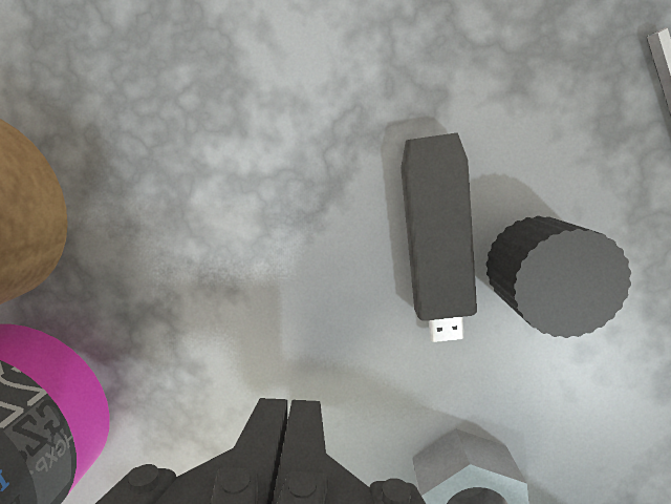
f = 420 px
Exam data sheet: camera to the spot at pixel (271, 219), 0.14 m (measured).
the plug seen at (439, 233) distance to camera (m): 0.129
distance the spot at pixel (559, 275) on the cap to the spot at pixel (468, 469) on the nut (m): 0.071
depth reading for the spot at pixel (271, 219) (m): 0.14
